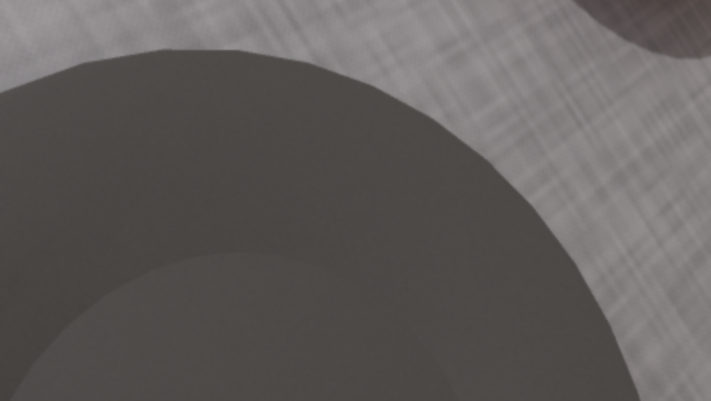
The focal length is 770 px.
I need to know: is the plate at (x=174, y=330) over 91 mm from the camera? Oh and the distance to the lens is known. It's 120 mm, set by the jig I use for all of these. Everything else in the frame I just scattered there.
Yes.

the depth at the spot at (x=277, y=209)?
132 mm.

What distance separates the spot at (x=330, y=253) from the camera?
137 mm.

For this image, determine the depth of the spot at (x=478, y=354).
146 mm.

